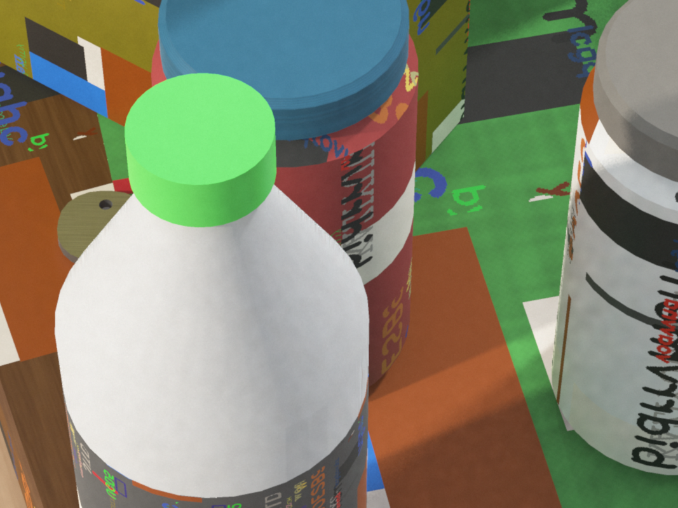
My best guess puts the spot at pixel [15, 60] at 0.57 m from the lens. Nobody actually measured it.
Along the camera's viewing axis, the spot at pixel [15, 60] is 0.78 m out.
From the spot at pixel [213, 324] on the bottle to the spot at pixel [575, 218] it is 0.15 m.
